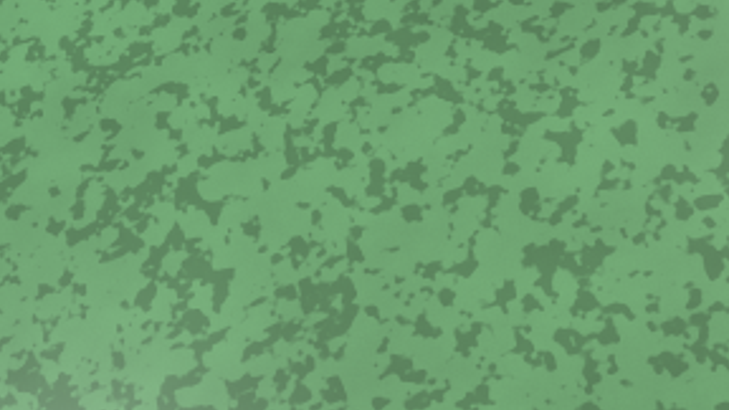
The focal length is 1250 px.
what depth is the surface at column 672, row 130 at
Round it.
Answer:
~43 centimetres
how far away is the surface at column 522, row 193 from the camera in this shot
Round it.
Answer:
~44 centimetres
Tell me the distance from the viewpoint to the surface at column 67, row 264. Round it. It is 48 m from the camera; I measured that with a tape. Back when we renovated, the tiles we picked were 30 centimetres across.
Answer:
It looks closer to 48 centimetres, so I'd double-check that 48 m.
